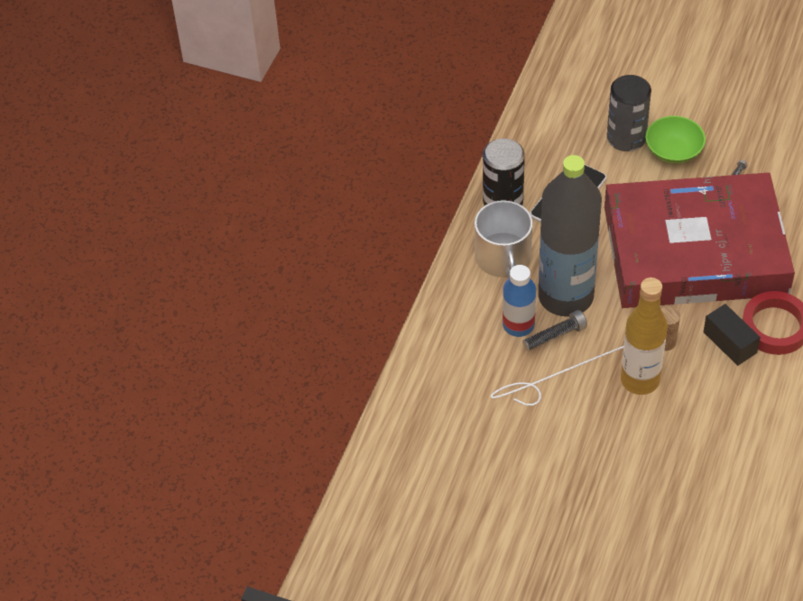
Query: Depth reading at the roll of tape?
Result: roughly 2.86 metres
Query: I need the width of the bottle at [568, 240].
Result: roughly 0.09 metres
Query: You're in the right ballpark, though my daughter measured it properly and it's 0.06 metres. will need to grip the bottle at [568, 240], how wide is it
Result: 0.06 metres
